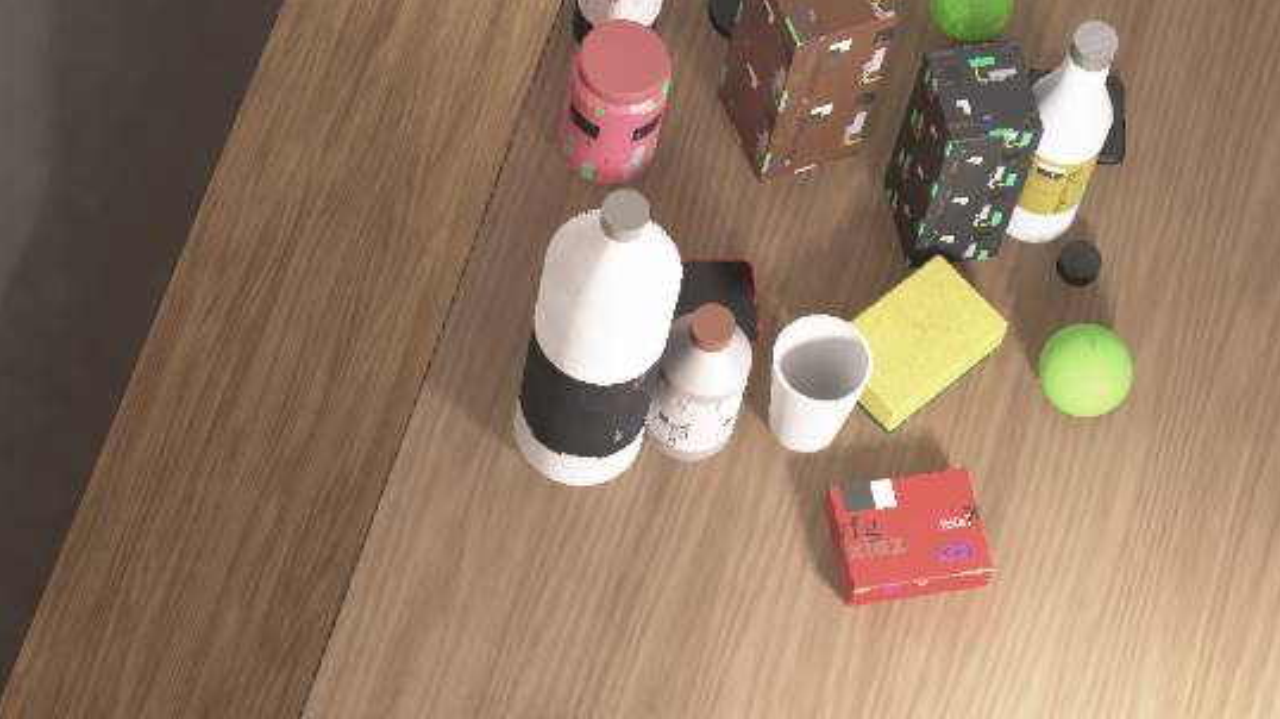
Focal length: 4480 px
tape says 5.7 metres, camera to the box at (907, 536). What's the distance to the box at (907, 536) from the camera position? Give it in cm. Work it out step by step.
Depth ≈ 570.0 cm (as stated)
There's nothing to calculate: the depth is 570.0 cm.
